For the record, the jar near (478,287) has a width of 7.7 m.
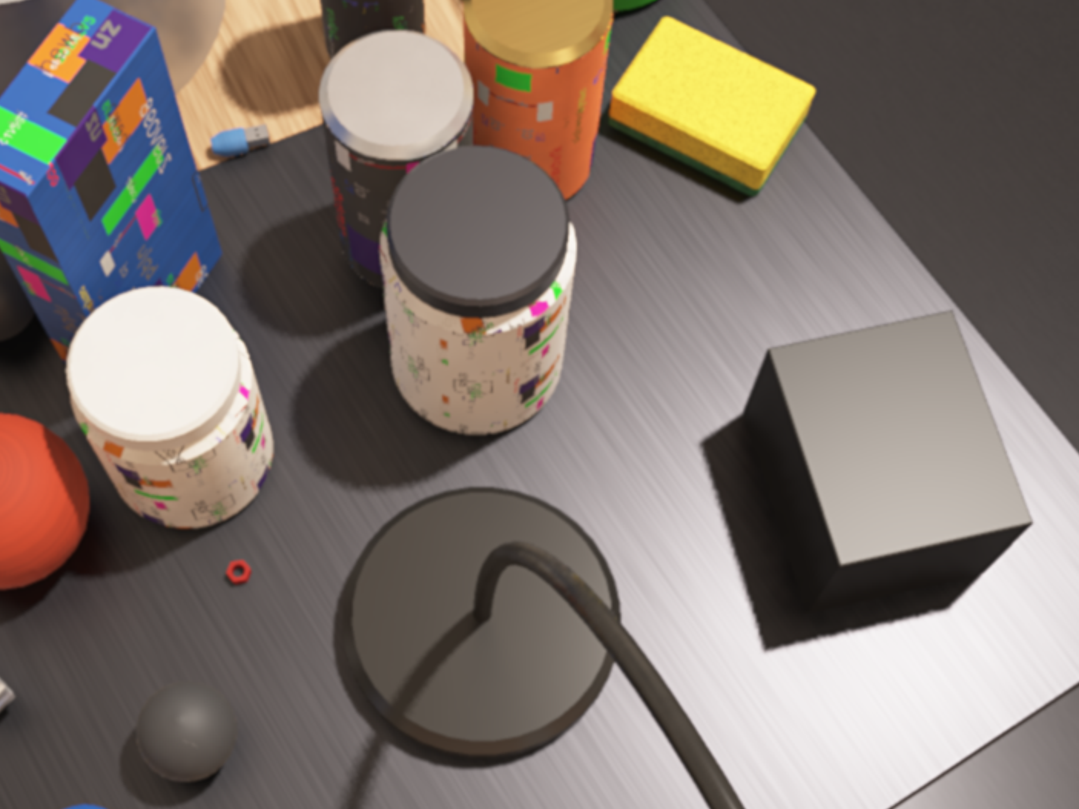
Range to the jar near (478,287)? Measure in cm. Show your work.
7.7 m can't be right, so I'll go by the picture.
Real size: about 7.7 cm
Endpoints: (384, 290), (570, 290)
Size in pixels = 570 - 384 = 186 px
Focal length: about 1530 px
Distance from the camera = focal length * real size / size in pixels = 1530 * 7.7 / 186 = 63.3 cm
